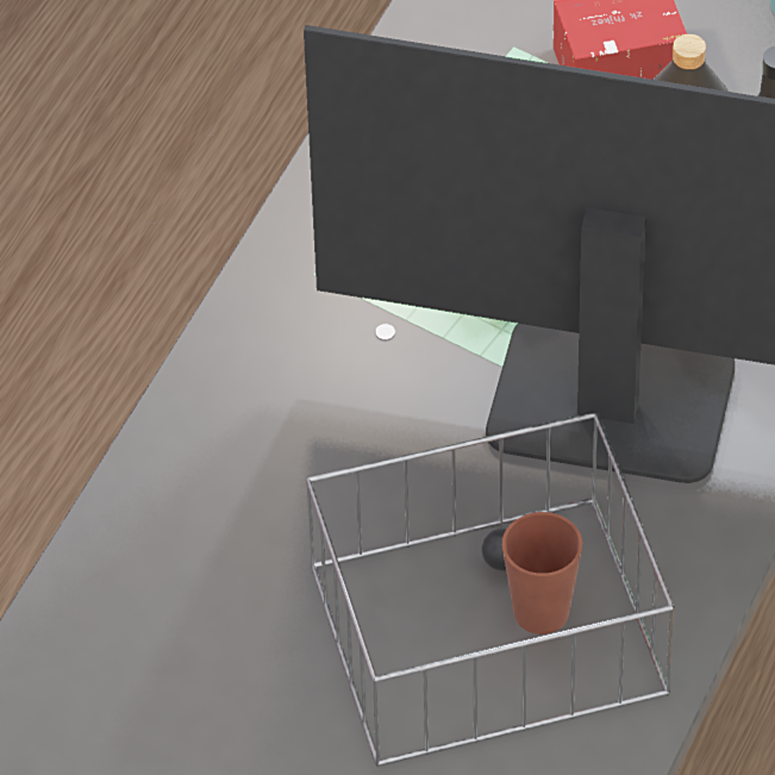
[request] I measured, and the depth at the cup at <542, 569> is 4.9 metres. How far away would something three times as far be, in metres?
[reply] 14.7 metres
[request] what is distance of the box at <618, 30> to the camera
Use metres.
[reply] ~5.41 metres
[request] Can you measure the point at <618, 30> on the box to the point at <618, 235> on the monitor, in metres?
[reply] ~0.64 metres
